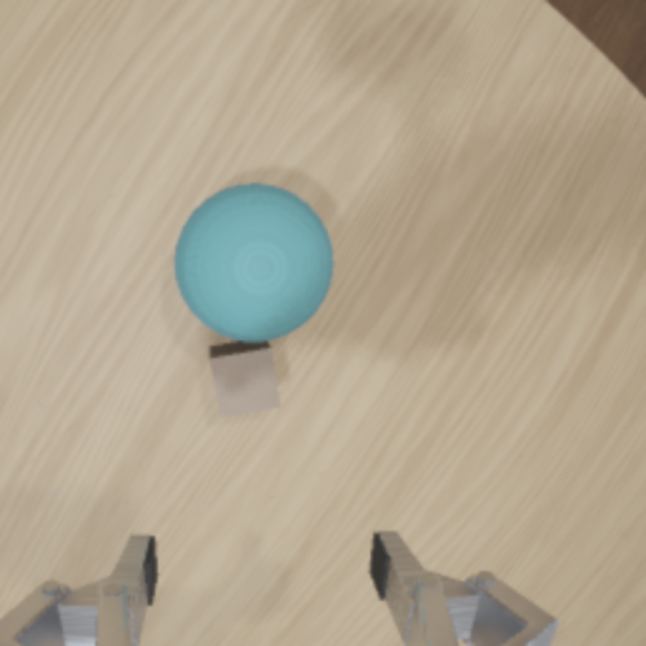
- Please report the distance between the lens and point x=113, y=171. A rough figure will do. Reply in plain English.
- 0.25m, roughly.
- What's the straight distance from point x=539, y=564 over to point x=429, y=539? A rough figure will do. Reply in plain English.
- Roughly 0.09m.
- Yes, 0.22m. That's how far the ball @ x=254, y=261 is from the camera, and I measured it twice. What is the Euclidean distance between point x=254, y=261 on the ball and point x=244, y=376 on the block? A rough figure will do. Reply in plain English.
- I get 0.07m.
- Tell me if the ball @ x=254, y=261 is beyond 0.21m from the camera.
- Yes.
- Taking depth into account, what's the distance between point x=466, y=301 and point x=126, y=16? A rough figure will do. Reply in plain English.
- Straight line: 0.24m.
